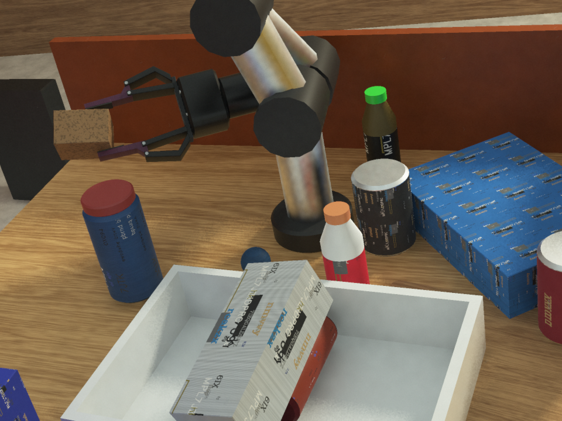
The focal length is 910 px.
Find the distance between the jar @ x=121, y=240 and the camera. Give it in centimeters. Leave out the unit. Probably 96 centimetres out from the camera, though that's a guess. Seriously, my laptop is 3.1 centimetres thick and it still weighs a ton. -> 114.1
